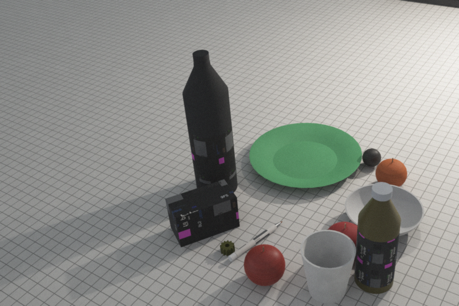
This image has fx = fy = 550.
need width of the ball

I'd put it at 38mm.

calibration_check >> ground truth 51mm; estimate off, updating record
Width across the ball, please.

Based on your figure, 51mm.

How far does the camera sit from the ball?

1550mm.

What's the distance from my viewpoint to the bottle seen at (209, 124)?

1383mm.

